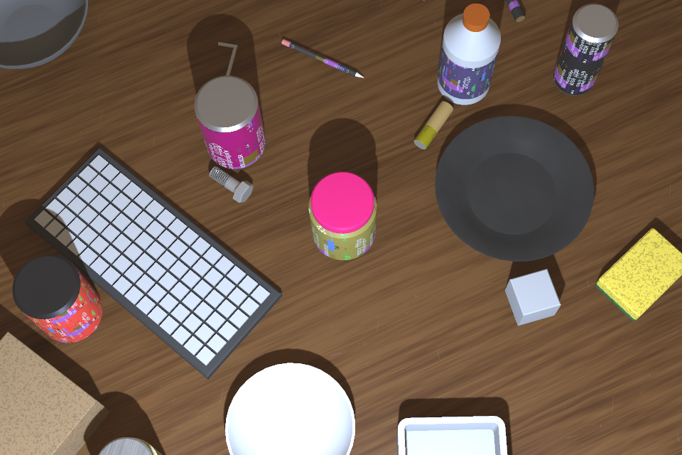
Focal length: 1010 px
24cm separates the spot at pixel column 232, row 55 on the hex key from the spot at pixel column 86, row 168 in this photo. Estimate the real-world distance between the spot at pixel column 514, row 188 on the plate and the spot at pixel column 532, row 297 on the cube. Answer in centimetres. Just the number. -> 15.8
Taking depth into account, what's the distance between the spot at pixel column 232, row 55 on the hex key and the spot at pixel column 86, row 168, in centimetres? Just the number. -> 24
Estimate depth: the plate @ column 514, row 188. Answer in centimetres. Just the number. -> 123.8
